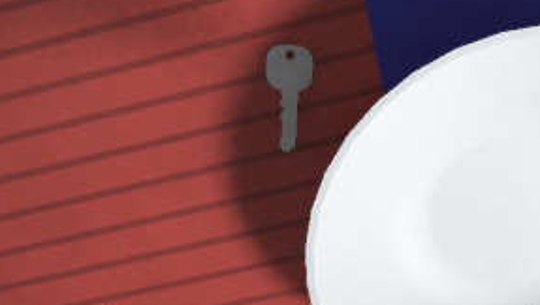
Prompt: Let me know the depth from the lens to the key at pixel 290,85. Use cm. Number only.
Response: 20.1

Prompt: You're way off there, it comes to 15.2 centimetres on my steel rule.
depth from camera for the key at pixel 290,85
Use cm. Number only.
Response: 15.2

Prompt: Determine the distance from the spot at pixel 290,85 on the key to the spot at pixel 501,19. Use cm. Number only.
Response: 7.1

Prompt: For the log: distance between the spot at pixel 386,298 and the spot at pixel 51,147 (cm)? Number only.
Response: 12.7

